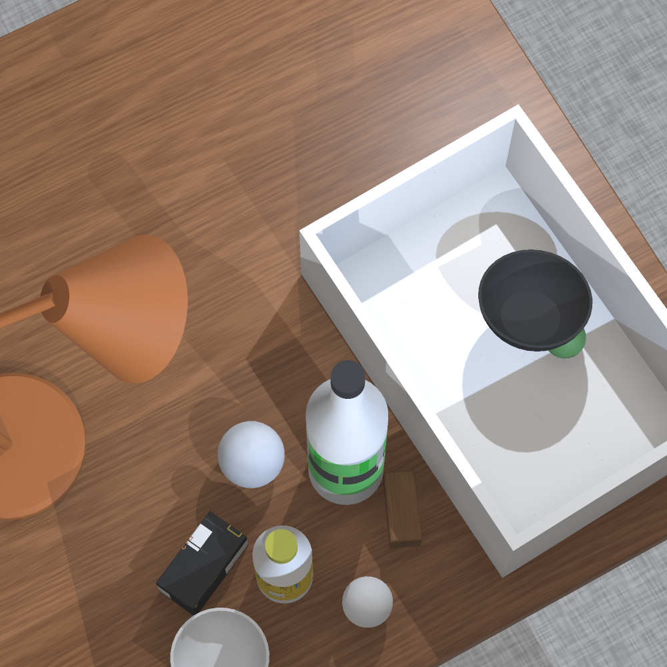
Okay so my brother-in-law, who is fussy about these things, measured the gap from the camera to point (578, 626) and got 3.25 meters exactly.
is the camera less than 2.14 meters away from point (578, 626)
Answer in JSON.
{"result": false}
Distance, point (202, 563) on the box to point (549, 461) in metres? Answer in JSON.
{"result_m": 0.42}
